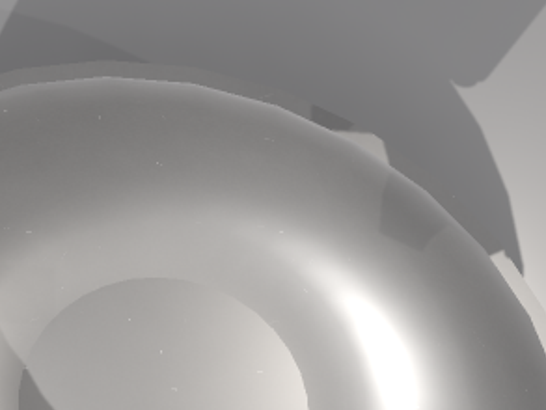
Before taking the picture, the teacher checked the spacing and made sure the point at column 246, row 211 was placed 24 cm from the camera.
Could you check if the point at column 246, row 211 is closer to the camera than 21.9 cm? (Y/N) N
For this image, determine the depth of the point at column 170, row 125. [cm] The depth is 21.8 cm.
